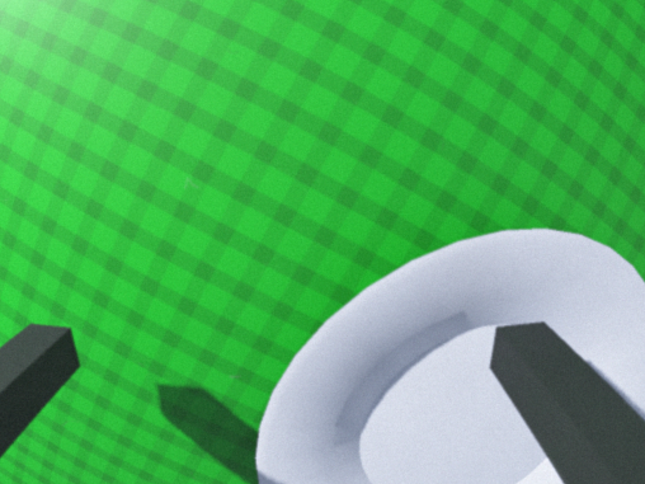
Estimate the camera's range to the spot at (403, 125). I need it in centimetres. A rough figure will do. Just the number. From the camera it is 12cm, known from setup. 12
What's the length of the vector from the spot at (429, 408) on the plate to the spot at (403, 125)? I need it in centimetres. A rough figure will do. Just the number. 9
